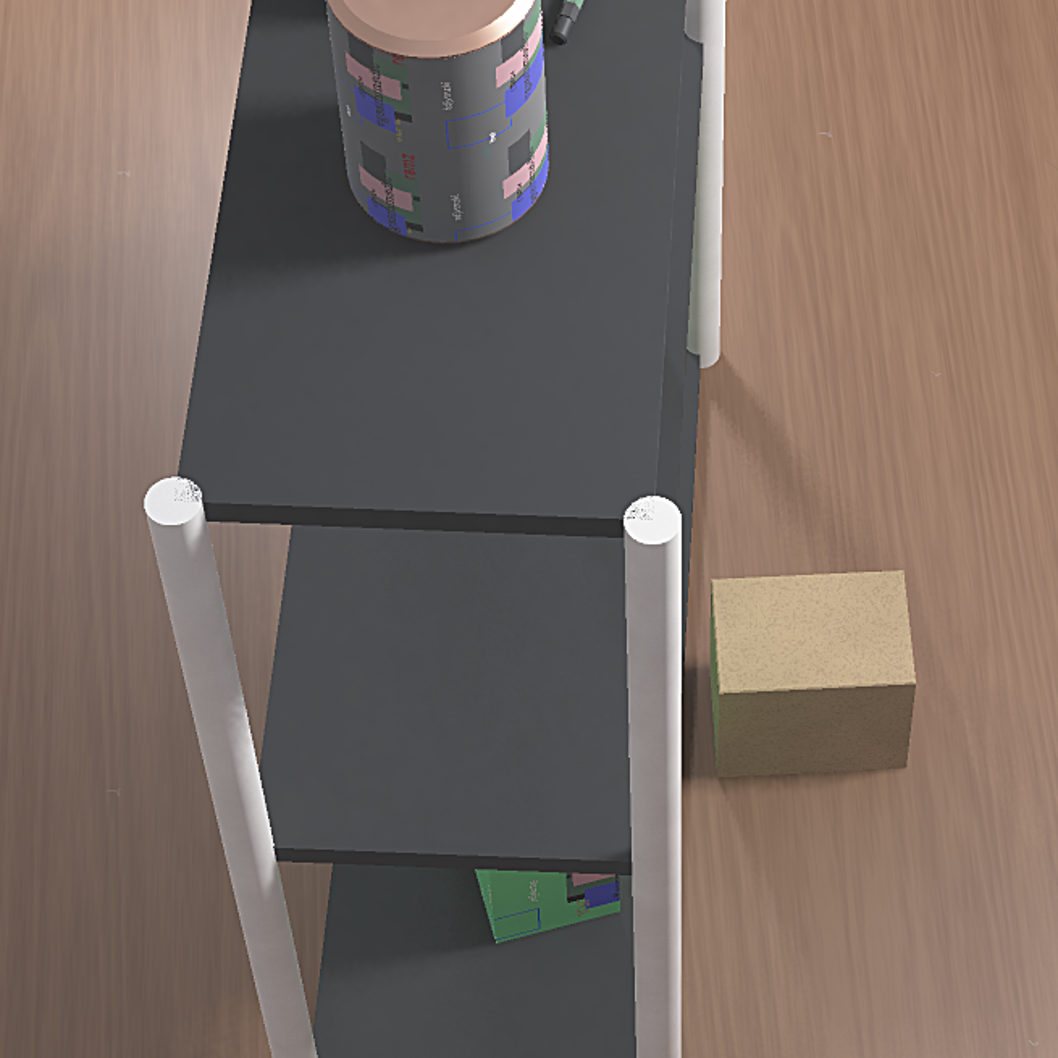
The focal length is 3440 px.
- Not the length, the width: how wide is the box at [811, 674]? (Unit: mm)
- About 97 millimeters.
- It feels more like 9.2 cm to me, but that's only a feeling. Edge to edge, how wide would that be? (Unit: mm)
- About 97 millimeters.
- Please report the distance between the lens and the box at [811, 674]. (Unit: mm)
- About 1657 millimeters.
